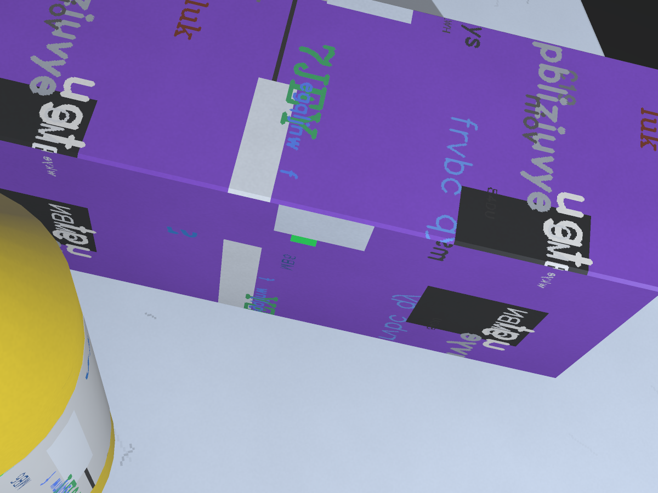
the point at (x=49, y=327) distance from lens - 0.15m
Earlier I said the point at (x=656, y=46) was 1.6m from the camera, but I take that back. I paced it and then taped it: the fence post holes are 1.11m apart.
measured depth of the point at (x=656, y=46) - 1.62m
